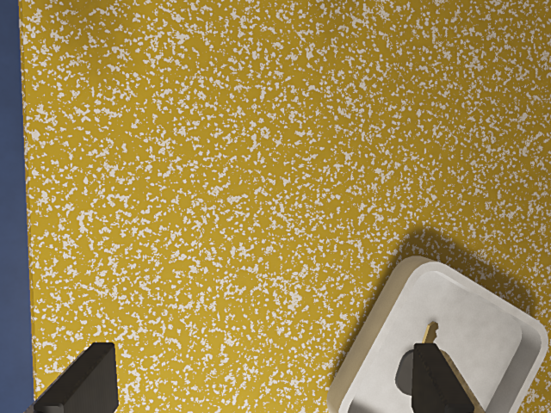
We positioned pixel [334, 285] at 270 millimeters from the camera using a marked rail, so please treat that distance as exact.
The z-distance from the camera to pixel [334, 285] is 270 millimeters.
